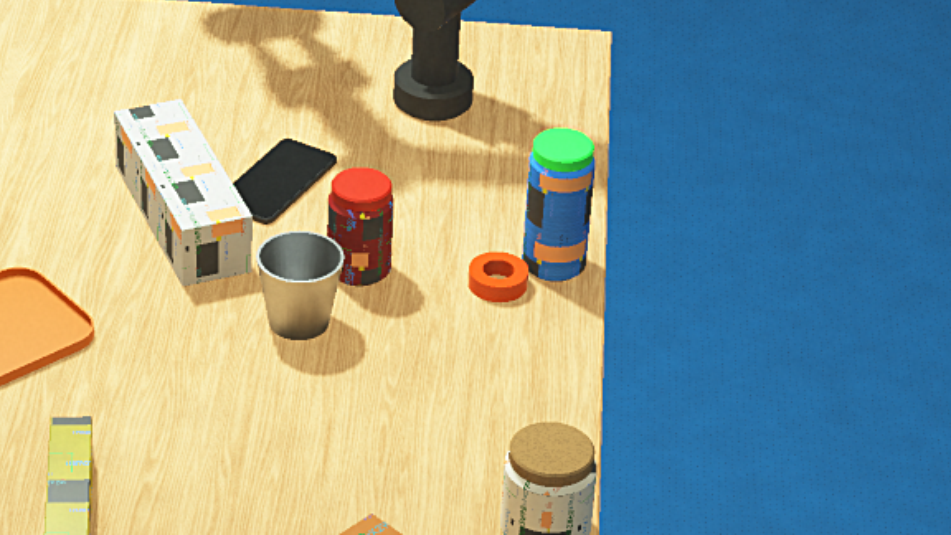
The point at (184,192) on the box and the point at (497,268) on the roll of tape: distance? Approx. 32 cm
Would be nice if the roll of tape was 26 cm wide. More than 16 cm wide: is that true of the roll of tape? No
